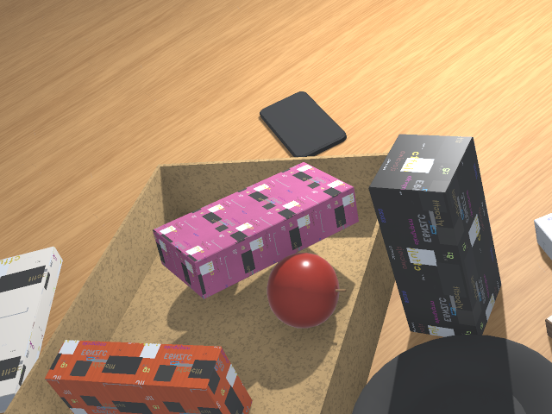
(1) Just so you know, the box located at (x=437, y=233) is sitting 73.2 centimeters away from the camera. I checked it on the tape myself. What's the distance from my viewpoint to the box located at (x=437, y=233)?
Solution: 73.2 centimeters
